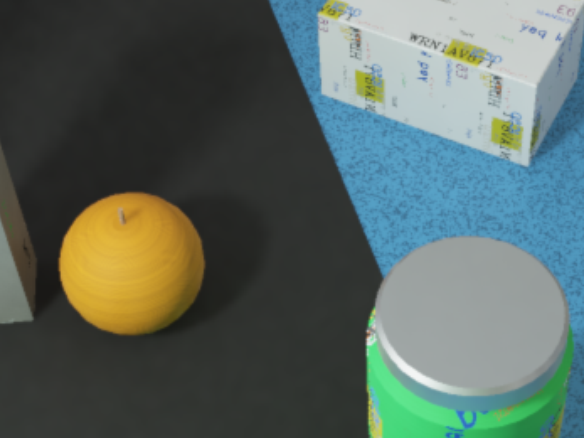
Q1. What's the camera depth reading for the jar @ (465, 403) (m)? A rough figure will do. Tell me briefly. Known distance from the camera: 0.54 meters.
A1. The distance between the lens and the jar @ (465, 403) is 0.54 meters.

